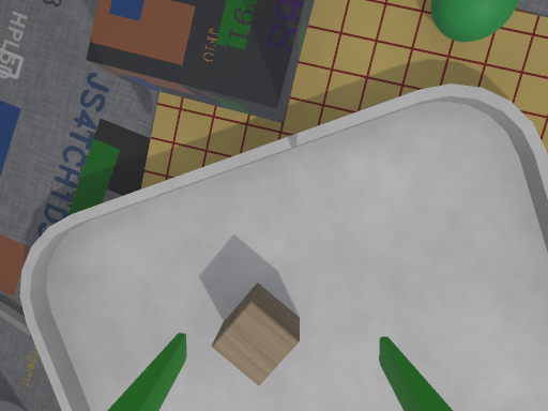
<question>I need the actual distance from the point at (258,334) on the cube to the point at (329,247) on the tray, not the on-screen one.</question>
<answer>0.065 metres.</answer>
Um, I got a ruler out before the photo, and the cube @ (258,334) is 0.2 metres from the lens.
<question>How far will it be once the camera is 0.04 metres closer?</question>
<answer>0.16 metres.</answer>
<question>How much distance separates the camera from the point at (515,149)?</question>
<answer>0.214 metres.</answer>
